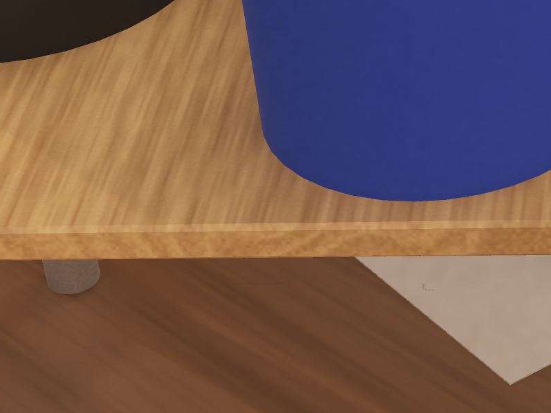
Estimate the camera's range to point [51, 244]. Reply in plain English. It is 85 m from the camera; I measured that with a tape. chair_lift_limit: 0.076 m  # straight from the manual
It looks closer to 0.422 m, so I'd double-check that 85 m.
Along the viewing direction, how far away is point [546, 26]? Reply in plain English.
The camera is 0.398 m from point [546, 26].
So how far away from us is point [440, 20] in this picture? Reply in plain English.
I'd estimate 0.39 m.
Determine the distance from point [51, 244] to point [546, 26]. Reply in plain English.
They're about 0.103 m apart.
